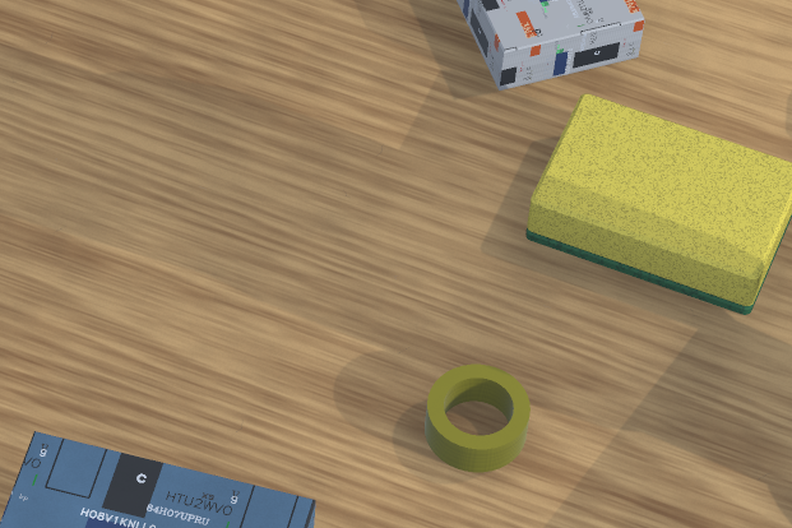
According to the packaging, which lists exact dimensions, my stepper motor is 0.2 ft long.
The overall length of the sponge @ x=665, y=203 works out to 0.4 ft.
